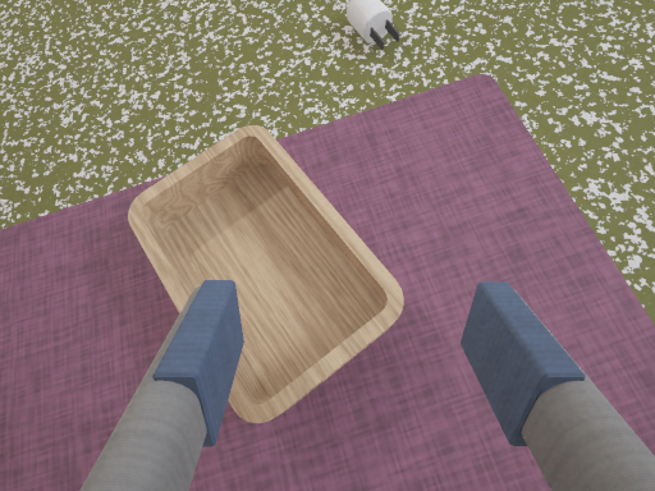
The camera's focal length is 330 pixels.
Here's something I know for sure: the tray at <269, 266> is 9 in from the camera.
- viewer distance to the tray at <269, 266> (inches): 9
